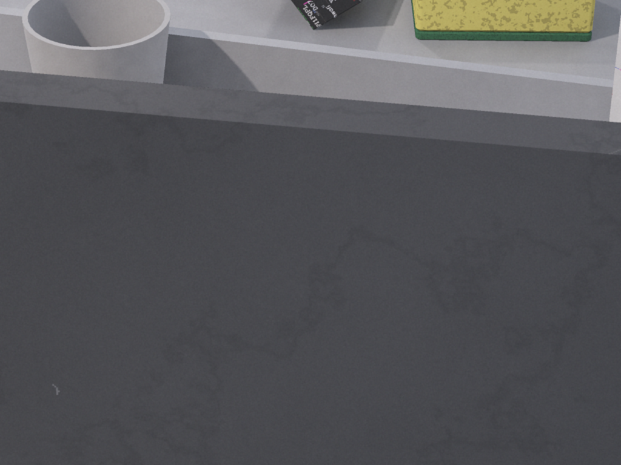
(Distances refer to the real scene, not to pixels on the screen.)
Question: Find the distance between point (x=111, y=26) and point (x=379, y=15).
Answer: 0.246 m

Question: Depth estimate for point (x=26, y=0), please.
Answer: 1.364 m

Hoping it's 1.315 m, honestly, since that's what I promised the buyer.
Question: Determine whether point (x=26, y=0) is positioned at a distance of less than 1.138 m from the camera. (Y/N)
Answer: N

